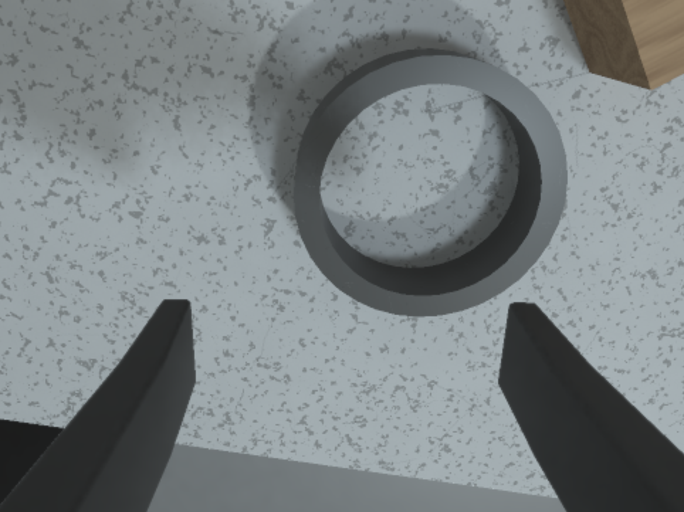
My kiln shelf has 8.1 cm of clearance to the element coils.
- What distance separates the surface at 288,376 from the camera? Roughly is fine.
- 26 cm
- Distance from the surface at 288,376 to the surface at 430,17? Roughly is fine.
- 16 cm
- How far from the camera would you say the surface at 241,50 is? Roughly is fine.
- 20 cm
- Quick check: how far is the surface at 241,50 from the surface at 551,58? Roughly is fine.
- 11 cm
